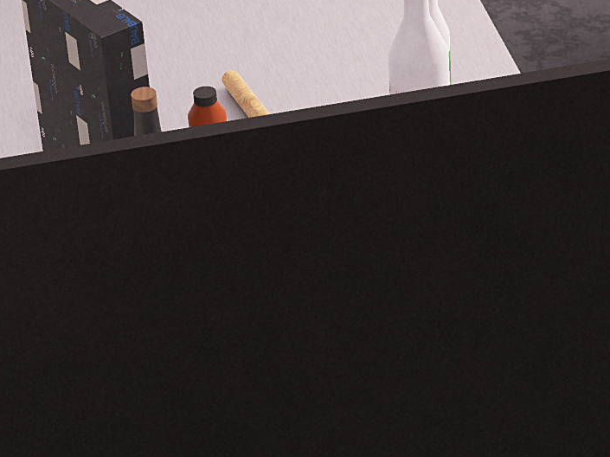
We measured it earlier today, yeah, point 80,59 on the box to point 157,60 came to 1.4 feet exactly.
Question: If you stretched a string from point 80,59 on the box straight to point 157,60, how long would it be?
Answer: 1.4 feet.

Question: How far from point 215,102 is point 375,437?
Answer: 2.5 feet.

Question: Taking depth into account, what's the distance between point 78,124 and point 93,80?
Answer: 0.3 feet.

